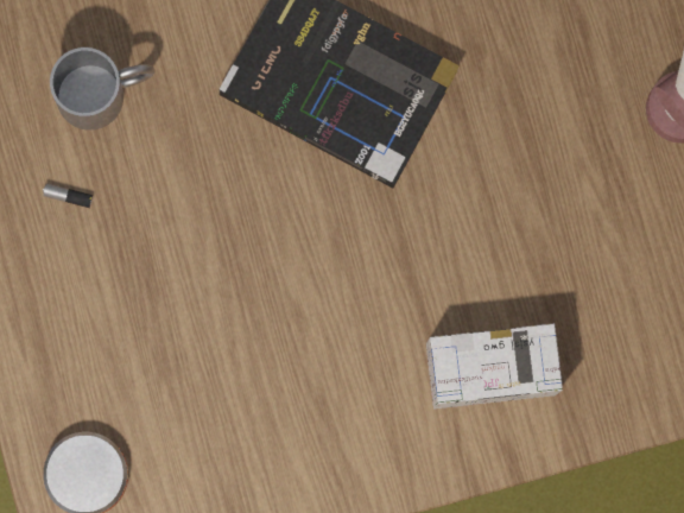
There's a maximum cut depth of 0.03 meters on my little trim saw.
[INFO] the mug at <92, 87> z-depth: 2.96 meters.
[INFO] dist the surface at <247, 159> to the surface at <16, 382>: 0.33 meters.
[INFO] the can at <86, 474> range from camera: 2.88 meters.
